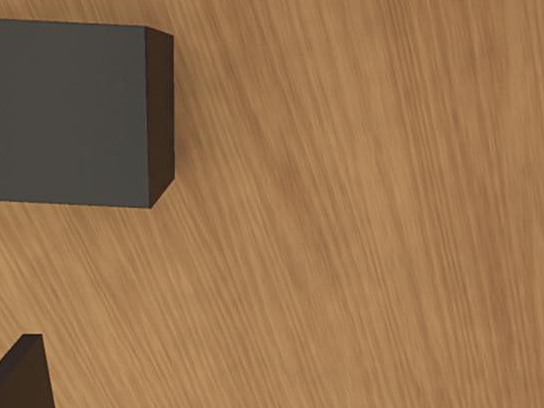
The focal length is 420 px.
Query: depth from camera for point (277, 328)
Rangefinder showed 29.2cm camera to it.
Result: The answer is 29.2cm.
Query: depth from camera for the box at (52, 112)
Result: The camera is 18.5cm from the box at (52, 112).
